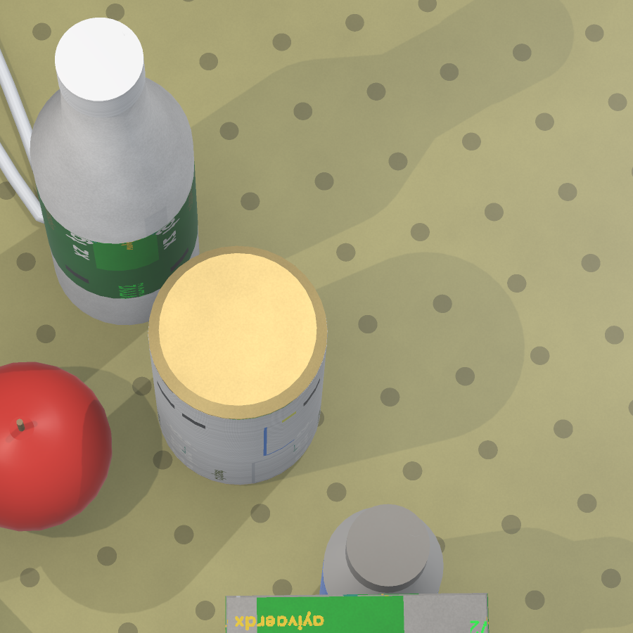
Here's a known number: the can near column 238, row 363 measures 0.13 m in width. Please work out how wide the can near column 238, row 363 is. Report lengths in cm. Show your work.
Real size ≈ 13.0 cm, as given
There's nothing to calculate: the width is 13.0 cm.
